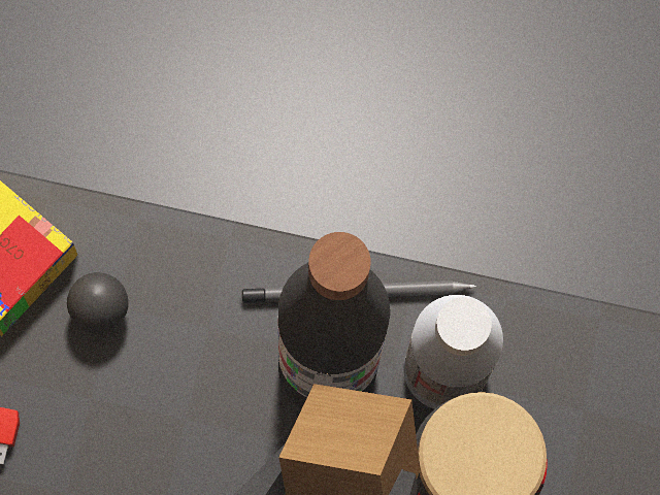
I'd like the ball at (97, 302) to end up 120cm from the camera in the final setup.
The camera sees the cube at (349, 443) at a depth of 84.8cm.
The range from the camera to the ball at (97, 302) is 104.5cm.
